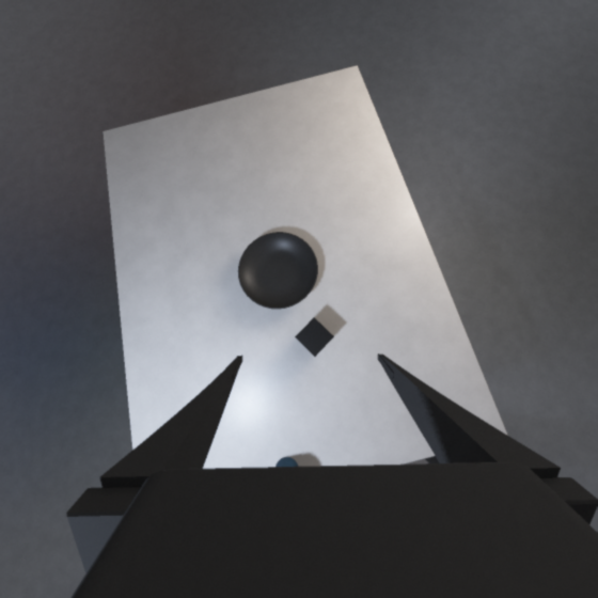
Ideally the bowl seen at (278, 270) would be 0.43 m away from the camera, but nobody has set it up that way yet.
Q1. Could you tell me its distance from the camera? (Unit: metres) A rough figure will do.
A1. About 0.49 m

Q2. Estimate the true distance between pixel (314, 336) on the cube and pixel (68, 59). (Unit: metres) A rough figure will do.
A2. About 2.8 m

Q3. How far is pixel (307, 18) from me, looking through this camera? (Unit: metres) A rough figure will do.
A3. About 1.56 m

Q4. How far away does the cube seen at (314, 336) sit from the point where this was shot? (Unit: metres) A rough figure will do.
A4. About 0.41 m

